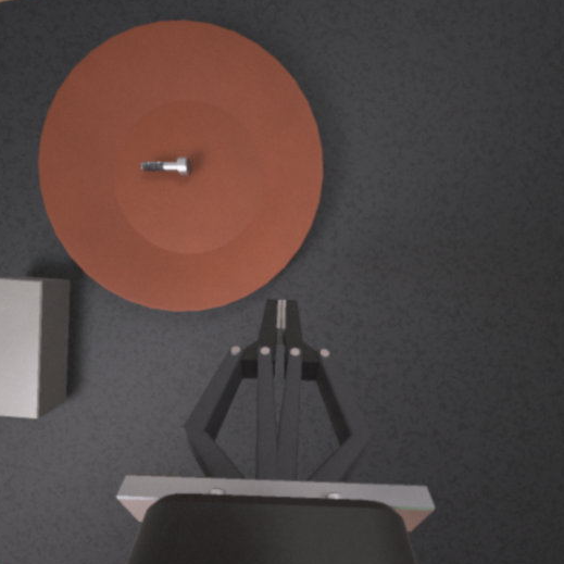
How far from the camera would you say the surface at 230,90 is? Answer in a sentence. The distance from the camera to the surface at 230,90 is 210 mm.
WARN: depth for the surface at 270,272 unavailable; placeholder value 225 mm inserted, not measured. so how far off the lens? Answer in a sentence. The distance between the lens and the surface at 270,272 is 205 mm.
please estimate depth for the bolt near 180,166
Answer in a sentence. The bolt near 180,166 is at a depth of 204 mm.
